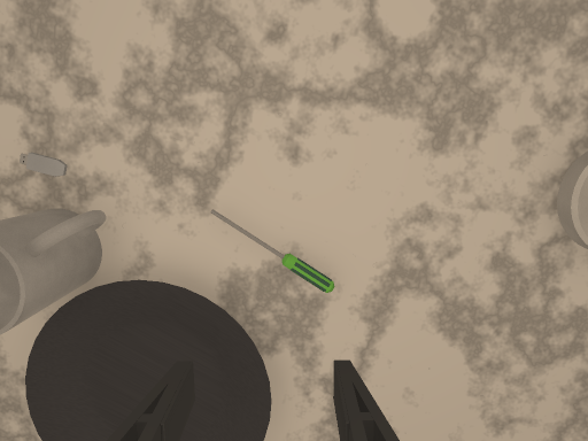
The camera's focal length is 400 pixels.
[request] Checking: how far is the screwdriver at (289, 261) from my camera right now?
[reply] The range from the camera to the screwdriver at (289, 261) is 32 cm.
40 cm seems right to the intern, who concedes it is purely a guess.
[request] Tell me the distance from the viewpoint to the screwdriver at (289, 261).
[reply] The range from the camera to the screwdriver at (289, 261) is 32 cm.
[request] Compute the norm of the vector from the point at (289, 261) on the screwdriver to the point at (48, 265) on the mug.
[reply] Taking depth into account, the point at (289, 261) on the screwdriver and the point at (48, 265) on the mug are 16.9 cm apart.
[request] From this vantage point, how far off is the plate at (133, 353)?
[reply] Seen from the camera, the plate at (133, 353) lies at a depth of 34.5 cm.
